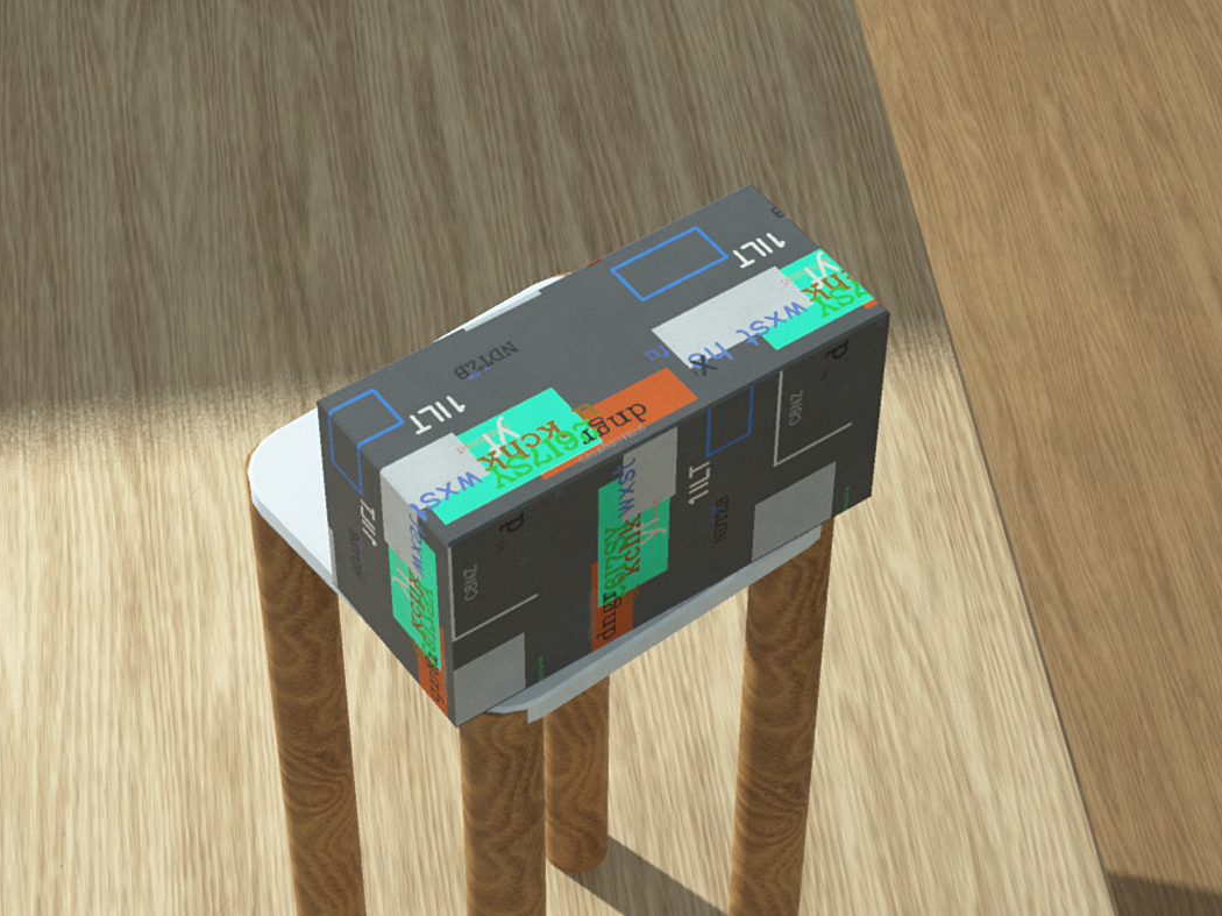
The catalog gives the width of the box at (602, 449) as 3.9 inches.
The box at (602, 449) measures 3.9 inches across.
